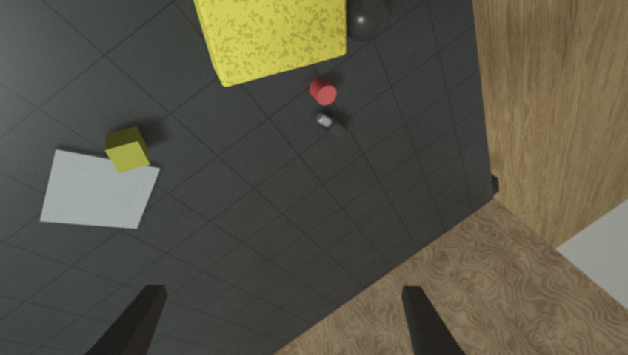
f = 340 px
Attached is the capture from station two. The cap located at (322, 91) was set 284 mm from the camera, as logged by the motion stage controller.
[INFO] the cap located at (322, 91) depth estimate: 284 mm
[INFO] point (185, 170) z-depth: 297 mm
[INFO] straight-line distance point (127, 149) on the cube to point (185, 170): 61 mm
